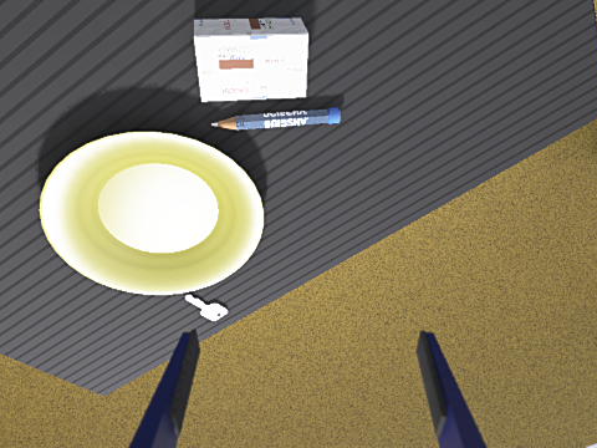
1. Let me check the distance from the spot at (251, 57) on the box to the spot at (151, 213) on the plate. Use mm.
149
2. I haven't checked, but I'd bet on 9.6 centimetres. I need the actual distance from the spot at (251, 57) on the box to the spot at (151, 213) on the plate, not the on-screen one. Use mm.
149
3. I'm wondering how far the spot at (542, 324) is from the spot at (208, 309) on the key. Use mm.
2313
